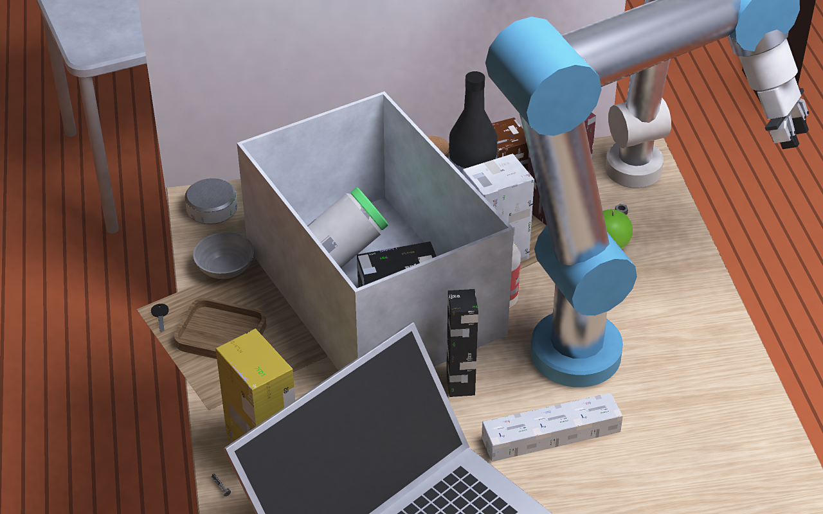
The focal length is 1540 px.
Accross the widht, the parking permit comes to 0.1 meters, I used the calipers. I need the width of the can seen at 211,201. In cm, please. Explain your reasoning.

Depth ≈ 255.2 cm
Edge pixels: (186, 204), (236, 198)
Apparent size = √((236 - 186)² + (204 - 198)²) = 50 px
Real size = depth · apparent size / focal length = 255.2 · 50 / 1540 = 8.3 cm
